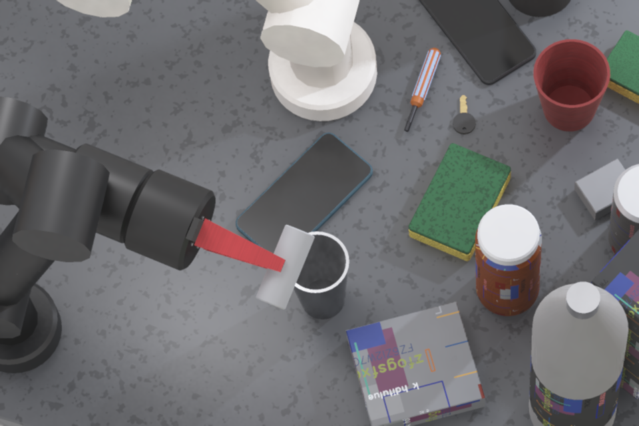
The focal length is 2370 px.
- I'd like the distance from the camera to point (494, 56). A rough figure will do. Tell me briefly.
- Looks like 2.5m.
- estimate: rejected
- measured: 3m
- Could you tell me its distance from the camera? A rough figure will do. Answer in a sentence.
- It's 3m away.
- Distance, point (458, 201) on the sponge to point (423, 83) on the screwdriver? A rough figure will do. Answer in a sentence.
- I get 0.2m.
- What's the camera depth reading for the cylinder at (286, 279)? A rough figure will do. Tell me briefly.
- 2.5m.
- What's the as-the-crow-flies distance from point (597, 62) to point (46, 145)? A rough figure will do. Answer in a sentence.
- I get 0.7m.
